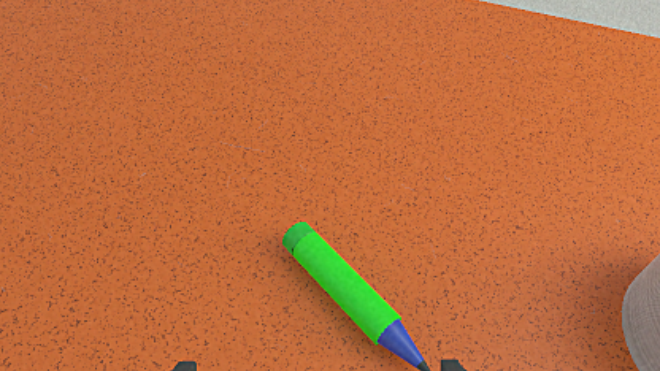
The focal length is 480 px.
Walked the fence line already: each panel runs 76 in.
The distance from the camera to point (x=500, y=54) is 15.8 in.
